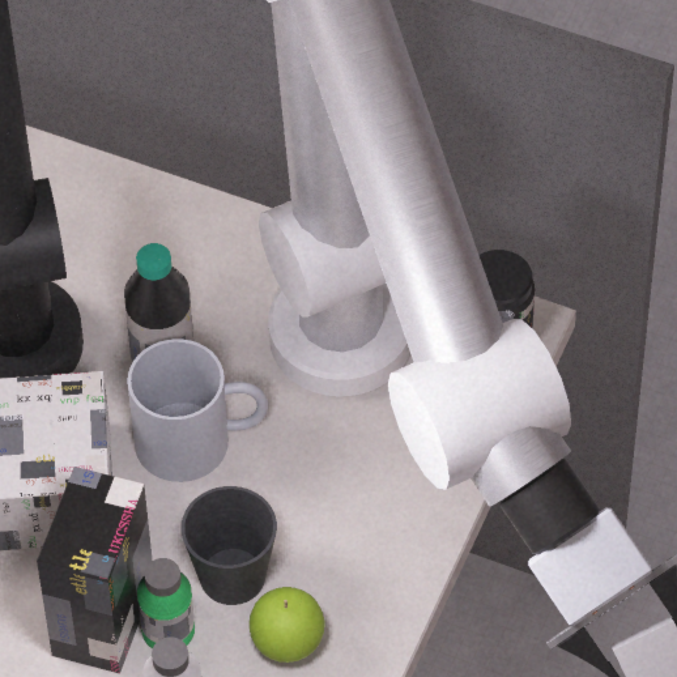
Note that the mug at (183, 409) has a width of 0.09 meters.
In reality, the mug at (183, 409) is 0.09 meters wide.
